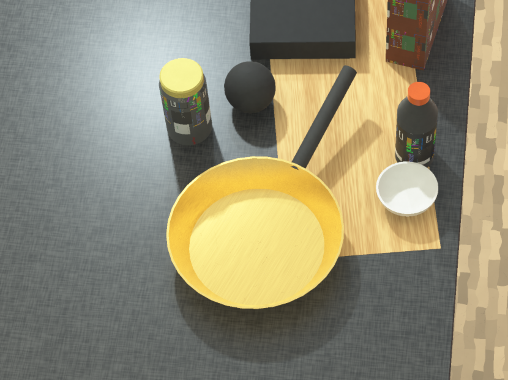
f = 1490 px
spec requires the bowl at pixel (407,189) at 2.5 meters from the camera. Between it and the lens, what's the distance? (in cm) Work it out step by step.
True size ≈ 8.1 cm
Endpoints: (386, 168), (427, 208)
Size in pixels = √((427 − 386)² + (208 − 168)²) = 57 px
Distance = focal length × true size / size in pixels = 1490 × 8.1 / 57 = 211.7 cm
